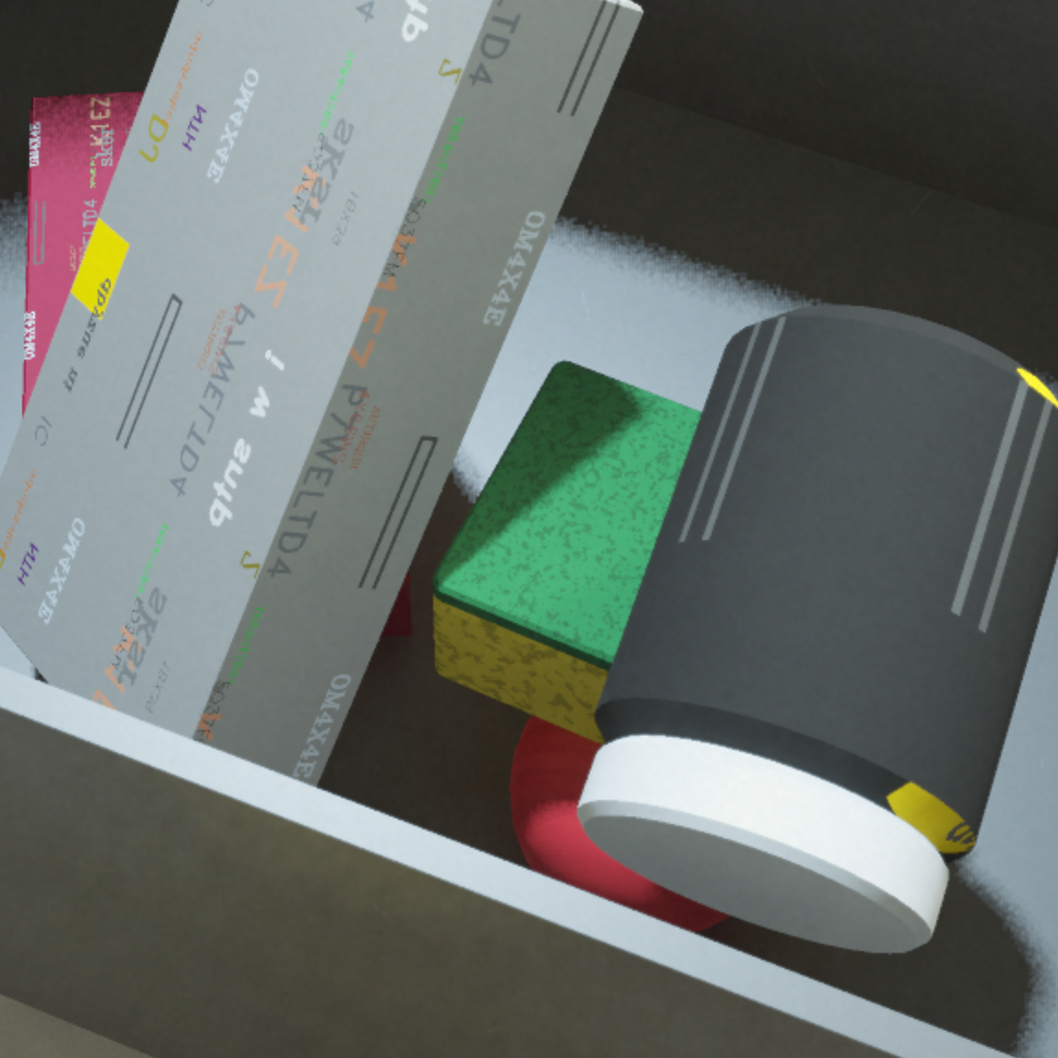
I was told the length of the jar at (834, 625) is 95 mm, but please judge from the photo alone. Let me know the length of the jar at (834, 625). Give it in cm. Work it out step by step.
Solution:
Depth ≈ 44.4 cm
Edges: (739, 916), (936, 325)
Span in pixels = sqrt((936 - 739)^2 + (916 - 325)^2) = 623 px
Focal length ≈ 2400 px
Physical span = depth * span in pixels / focal length = 44.4 * 623 / 2400 = 11.5 cm
